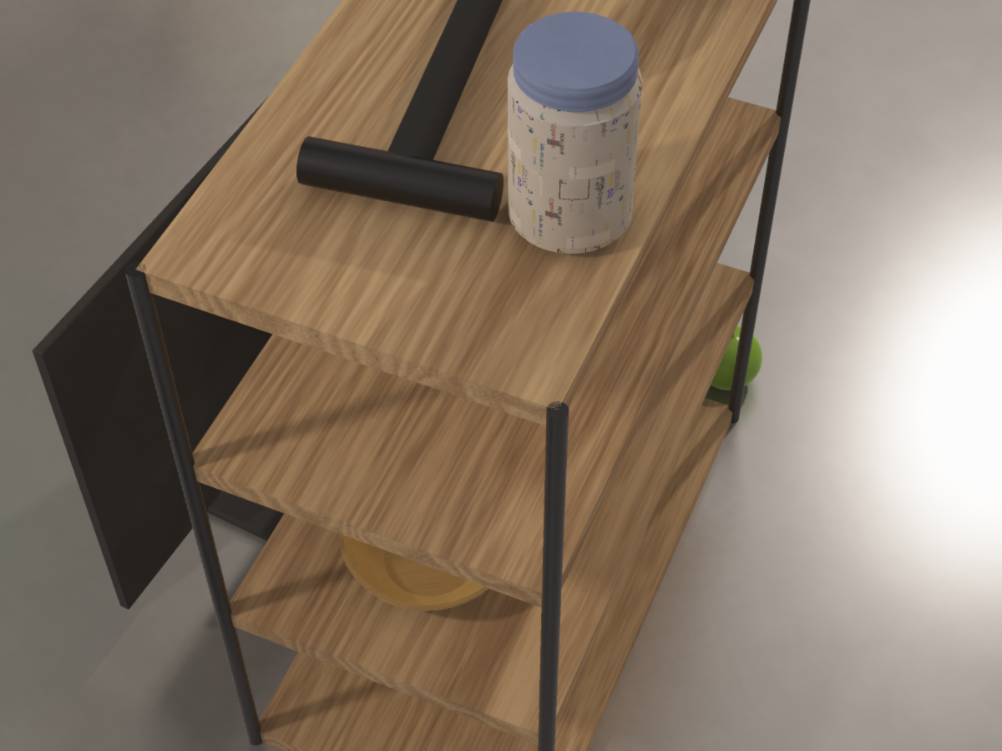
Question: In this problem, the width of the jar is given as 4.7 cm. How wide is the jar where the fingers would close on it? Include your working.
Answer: Physical size = 4.7 cm (from the question)
No estimate is needed, so the answer is 4.7 cm.
